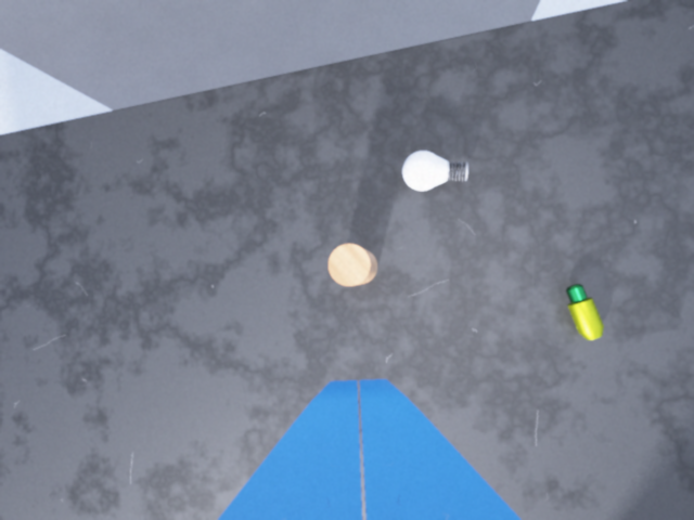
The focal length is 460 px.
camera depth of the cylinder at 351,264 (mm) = 343
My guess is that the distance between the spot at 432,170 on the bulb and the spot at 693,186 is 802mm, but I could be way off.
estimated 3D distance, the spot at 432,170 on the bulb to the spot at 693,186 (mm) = 216
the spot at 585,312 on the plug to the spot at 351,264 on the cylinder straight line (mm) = 194
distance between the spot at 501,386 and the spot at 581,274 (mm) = 117
